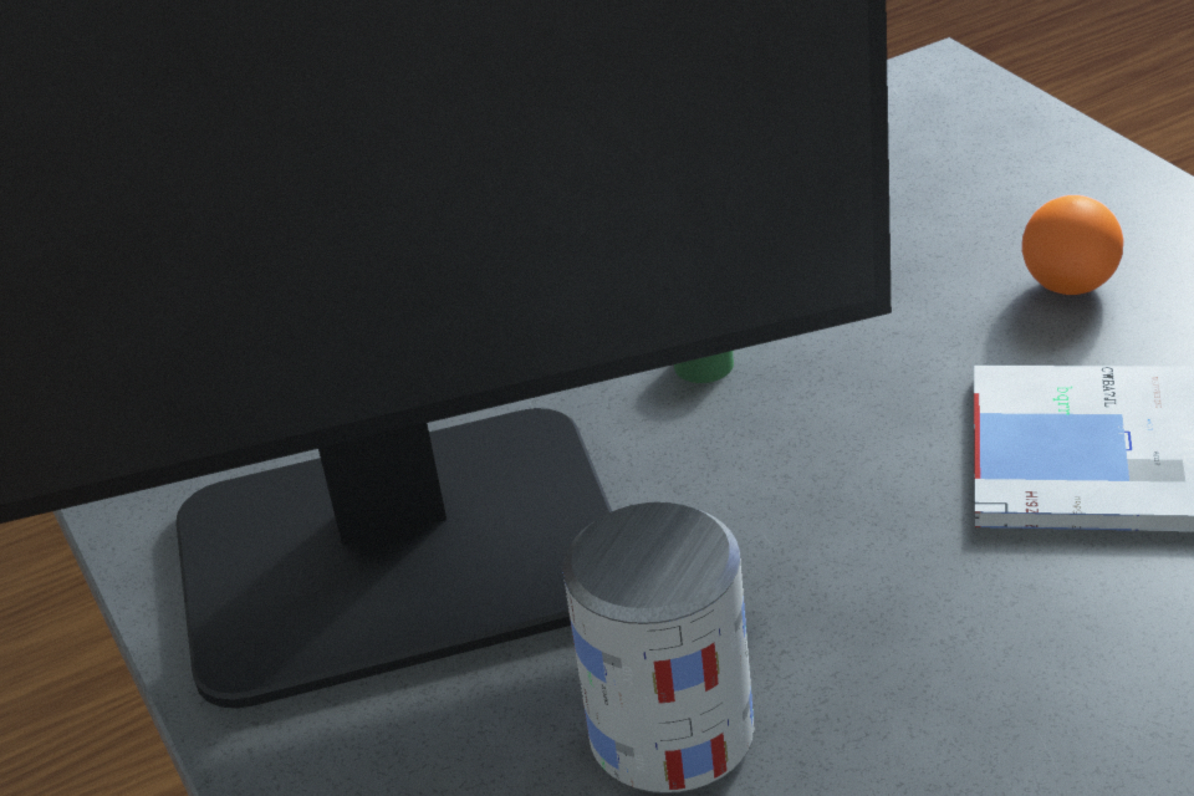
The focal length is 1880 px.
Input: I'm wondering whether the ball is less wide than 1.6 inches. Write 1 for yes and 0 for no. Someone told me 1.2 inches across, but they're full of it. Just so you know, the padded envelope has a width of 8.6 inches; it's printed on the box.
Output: 0
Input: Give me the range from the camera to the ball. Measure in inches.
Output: 41.3 inches
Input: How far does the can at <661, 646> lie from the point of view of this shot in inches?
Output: 30 inches
